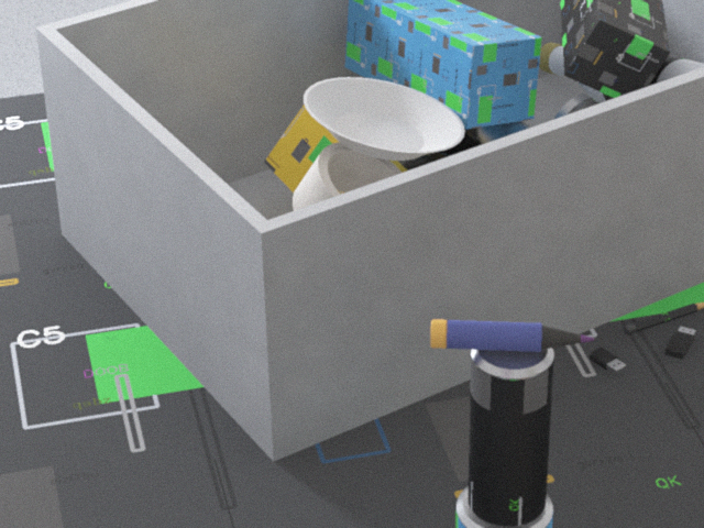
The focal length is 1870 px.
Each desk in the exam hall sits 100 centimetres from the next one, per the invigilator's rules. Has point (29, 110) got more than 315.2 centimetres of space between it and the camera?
No
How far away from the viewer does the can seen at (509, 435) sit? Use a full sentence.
In camera coordinates, the can seen at (509, 435) has a depth of 120.8 centimetres.
